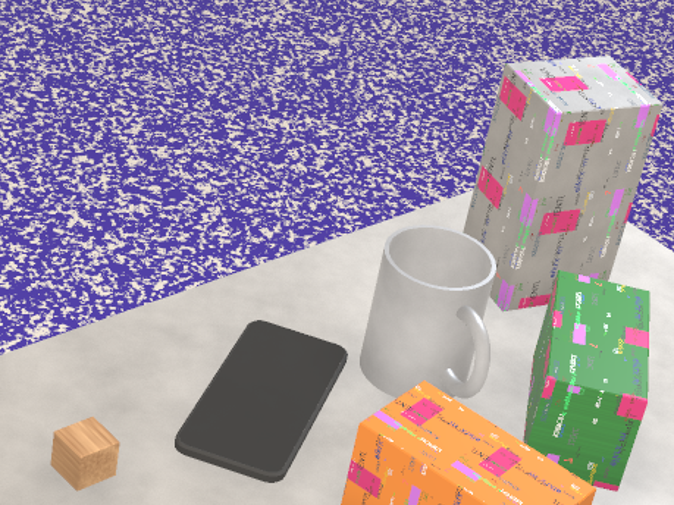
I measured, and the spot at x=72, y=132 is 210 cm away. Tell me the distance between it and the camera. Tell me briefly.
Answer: Depth: 210 cm.
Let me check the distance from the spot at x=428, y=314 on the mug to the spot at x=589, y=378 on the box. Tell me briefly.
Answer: Straight line: 8.9 cm.
